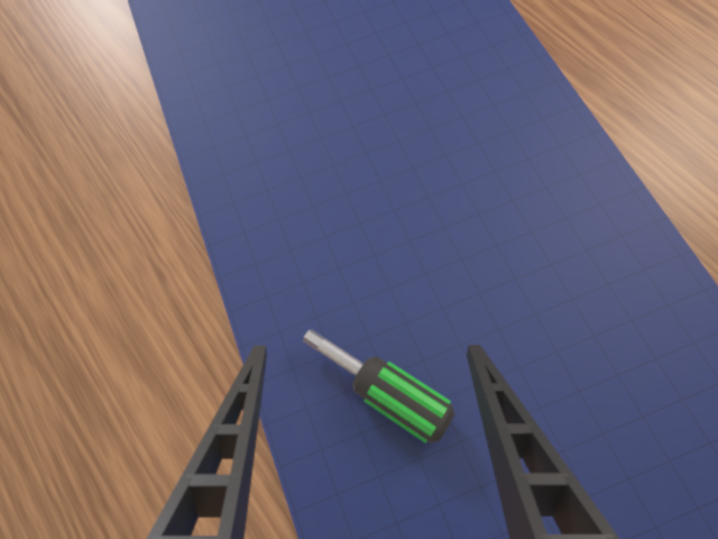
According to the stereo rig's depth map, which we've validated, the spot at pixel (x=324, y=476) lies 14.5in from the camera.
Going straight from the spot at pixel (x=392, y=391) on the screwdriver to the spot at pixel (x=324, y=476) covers 3.2in.
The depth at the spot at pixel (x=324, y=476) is 14.5in.
